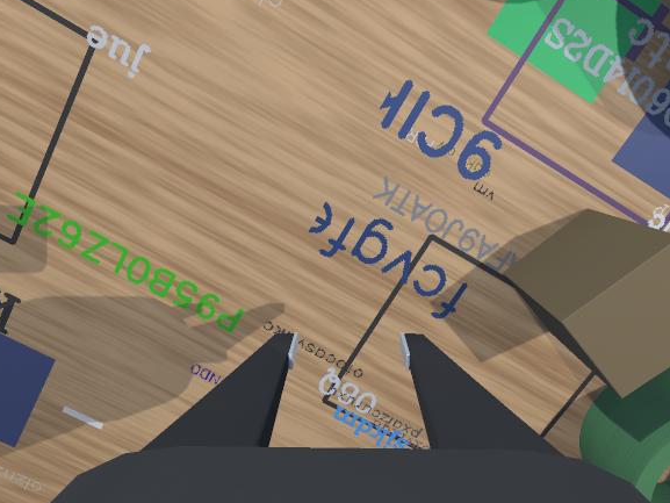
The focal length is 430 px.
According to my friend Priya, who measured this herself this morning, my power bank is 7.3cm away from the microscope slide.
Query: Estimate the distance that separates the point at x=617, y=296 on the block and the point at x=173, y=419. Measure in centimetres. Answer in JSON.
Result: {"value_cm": 24.5}
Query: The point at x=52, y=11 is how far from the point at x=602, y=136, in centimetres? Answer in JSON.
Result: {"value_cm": 27.8}
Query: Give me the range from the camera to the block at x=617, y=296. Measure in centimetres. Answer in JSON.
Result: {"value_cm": 17.1}
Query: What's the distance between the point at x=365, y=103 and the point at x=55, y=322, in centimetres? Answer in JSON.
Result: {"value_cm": 21.2}
